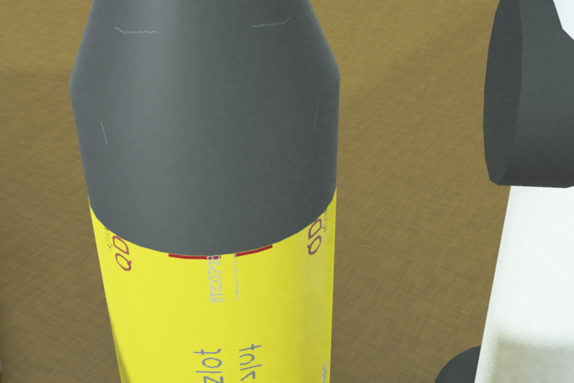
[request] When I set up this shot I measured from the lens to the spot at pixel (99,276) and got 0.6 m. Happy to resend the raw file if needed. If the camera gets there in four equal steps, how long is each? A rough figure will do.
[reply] 0.15 m.
